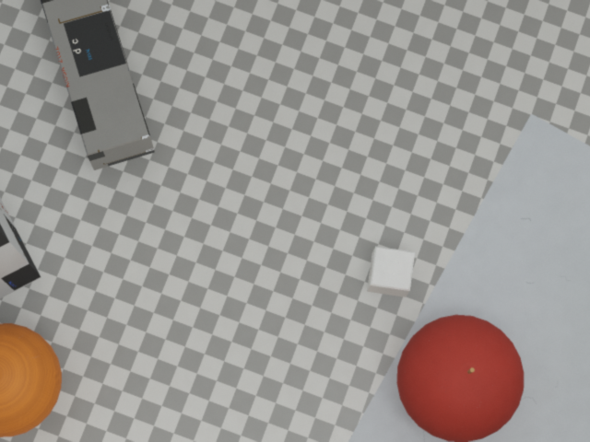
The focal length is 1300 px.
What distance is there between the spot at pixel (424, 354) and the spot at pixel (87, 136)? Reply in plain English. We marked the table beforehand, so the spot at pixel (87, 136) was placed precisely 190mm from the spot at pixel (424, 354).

Measured point to point, the spot at pixel (424, 354) and the spot at pixel (87, 136) are 190mm apart.

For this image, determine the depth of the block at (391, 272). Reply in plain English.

The camera is separated from the block at (391, 272) by 620mm.

